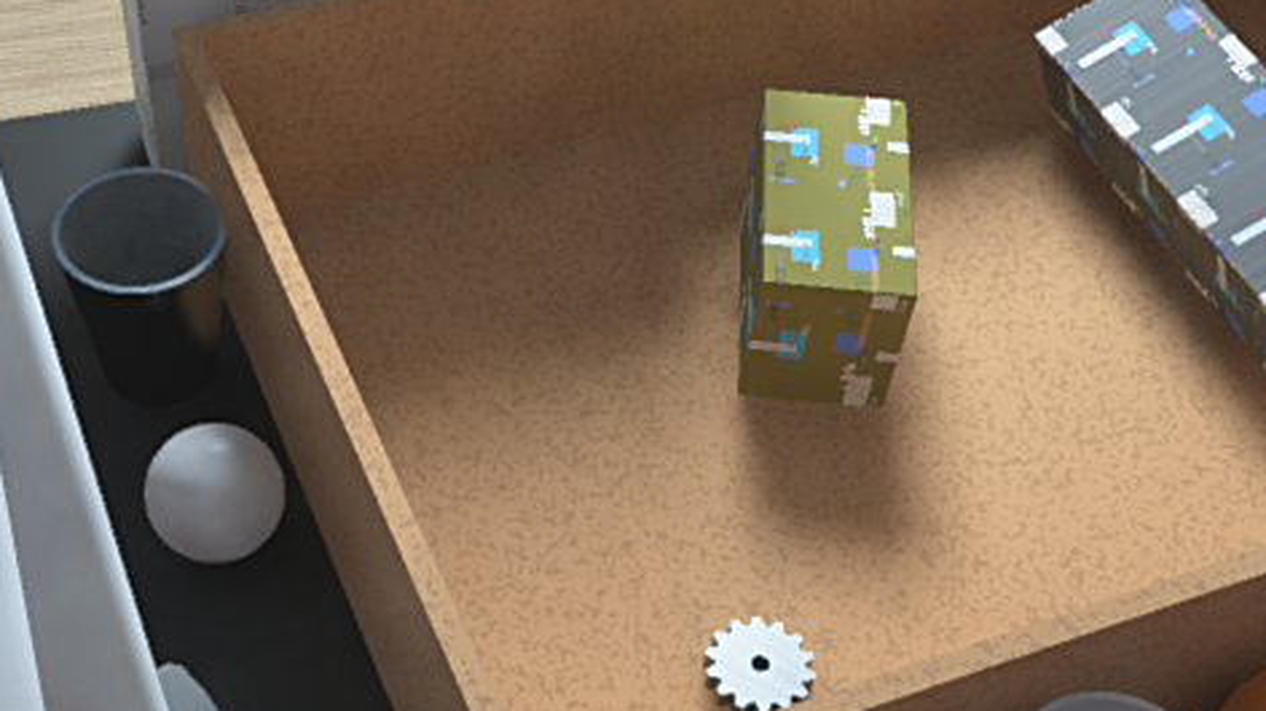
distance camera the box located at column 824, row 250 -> around 31.4 in
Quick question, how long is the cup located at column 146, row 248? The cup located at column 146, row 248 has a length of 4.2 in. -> 4.2 in
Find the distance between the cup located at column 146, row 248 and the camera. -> around 34.5 in
